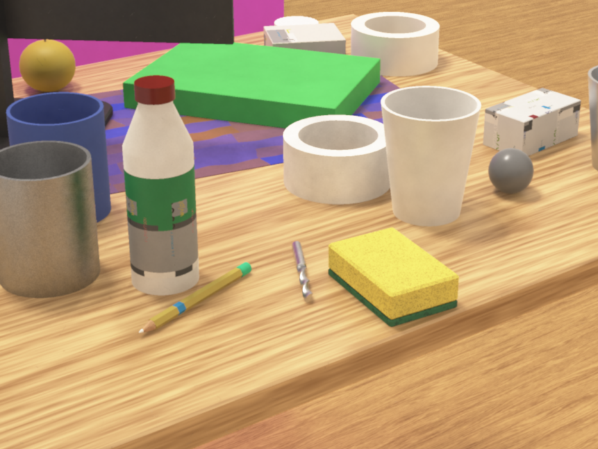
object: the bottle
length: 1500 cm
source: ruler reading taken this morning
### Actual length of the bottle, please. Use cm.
1500 cm can't be right. It looks like about 17.3 cm.

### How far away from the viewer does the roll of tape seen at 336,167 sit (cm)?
108 cm or so.

